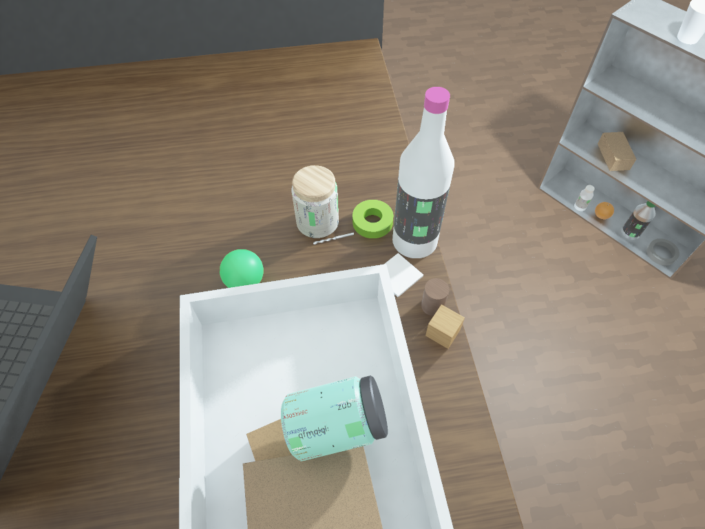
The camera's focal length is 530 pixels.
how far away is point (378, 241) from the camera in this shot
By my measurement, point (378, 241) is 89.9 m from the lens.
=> I think there's been a mix-up: it looks like 89.9 centimetres, not 89.9 m.
